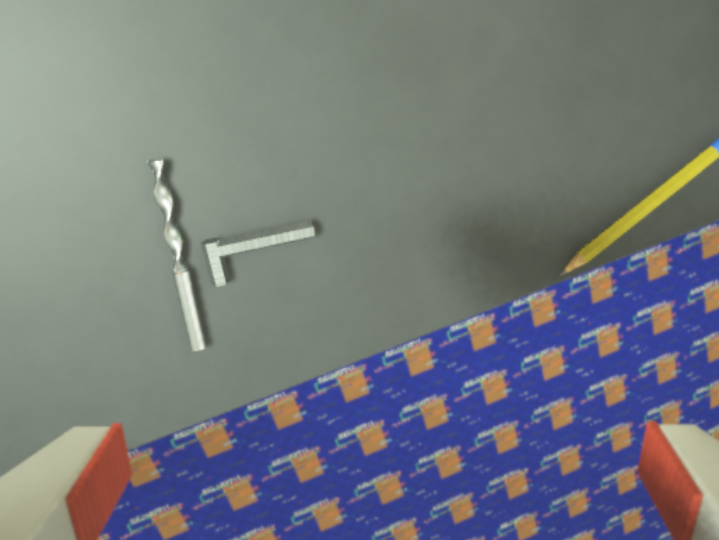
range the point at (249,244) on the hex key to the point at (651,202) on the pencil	23.5 centimetres
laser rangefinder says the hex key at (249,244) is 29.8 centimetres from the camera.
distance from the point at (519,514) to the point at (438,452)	33.1 centimetres
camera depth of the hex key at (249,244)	29.8 centimetres
